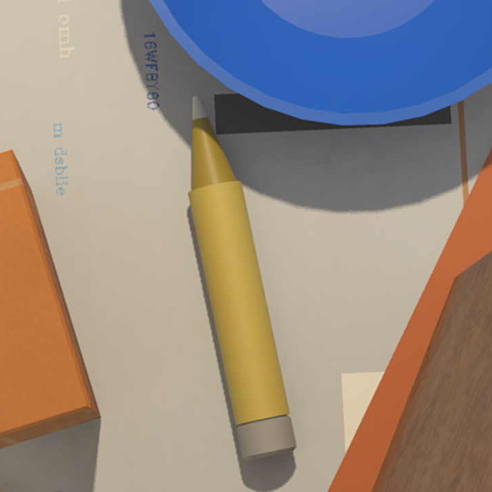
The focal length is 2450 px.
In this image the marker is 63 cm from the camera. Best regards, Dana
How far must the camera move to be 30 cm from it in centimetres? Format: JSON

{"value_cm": 33}

